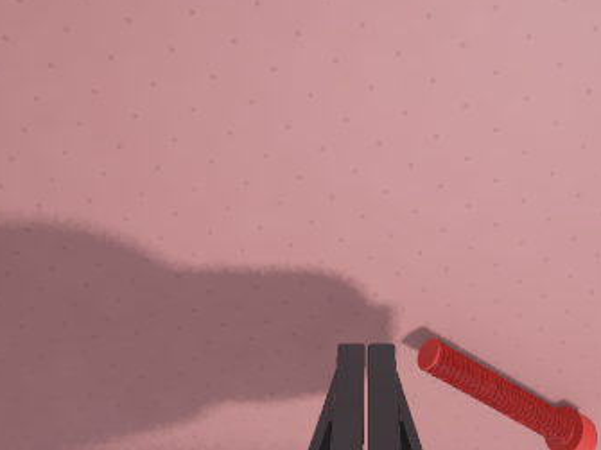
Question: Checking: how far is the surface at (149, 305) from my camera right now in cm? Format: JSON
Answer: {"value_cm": 15.3}

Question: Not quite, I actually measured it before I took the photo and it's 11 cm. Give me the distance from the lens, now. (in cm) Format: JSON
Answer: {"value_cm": 11}

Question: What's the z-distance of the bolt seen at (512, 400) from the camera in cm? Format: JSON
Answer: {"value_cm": 10.2}

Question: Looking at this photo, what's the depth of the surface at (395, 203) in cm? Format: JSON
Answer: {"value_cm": 8.6}

